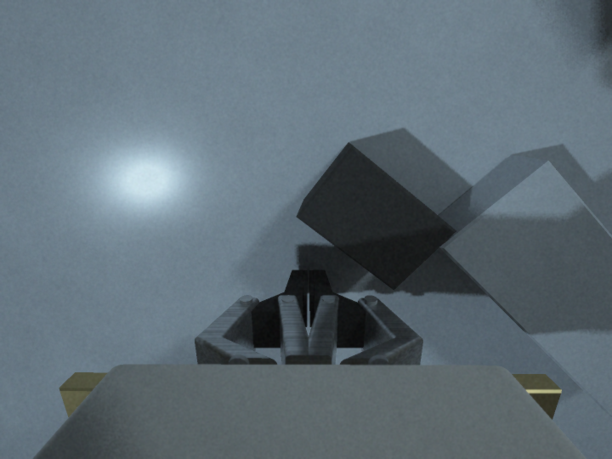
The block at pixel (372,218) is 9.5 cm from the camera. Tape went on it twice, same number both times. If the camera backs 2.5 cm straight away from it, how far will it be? It works out to 12 cm.
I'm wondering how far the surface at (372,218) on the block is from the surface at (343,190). 1.4 cm
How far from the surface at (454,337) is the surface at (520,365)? 3.7 cm
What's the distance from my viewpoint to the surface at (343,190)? The camera is 9.3 cm from the surface at (343,190).
